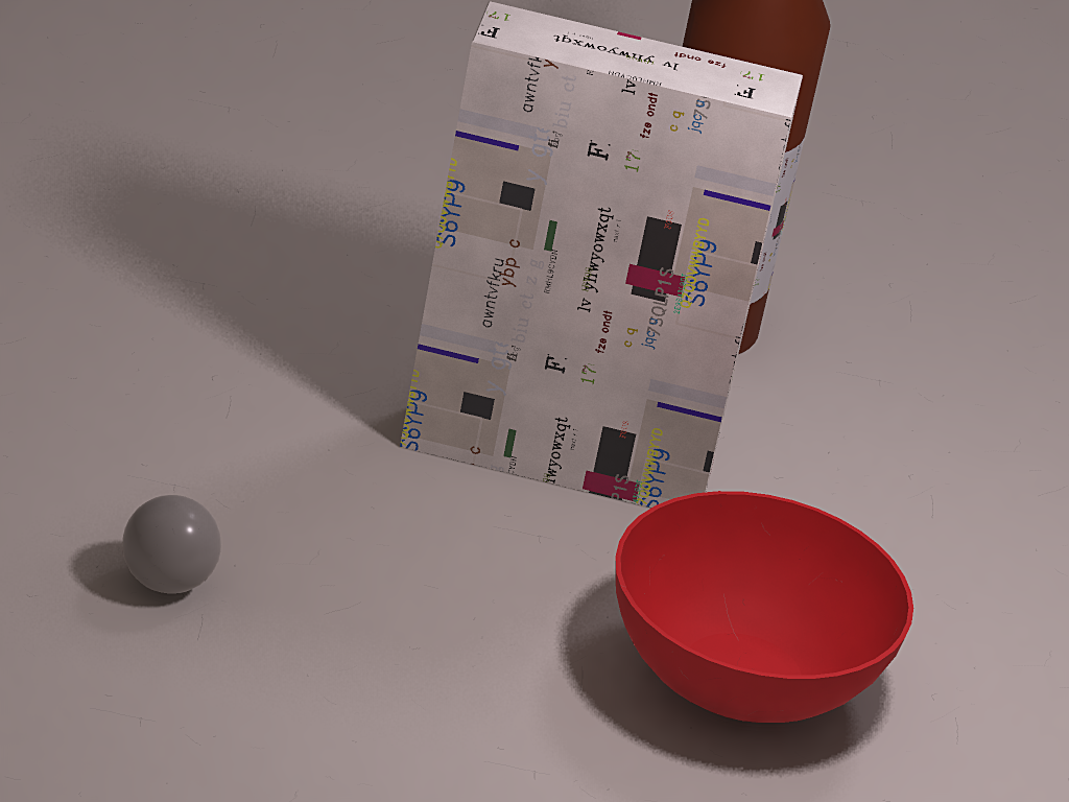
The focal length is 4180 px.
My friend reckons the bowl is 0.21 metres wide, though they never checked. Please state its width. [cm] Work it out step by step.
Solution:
Distance from the camera ≈ 237.1 cm
Endpoints: (615, 576), (903, 640)
Apparent size = √((903 - 615)² + (640 - 576)²) = 295 px
Real size = distance from the camera · apparent size / focal length = 237.1 · 295 / 4180 = 16.7 cm
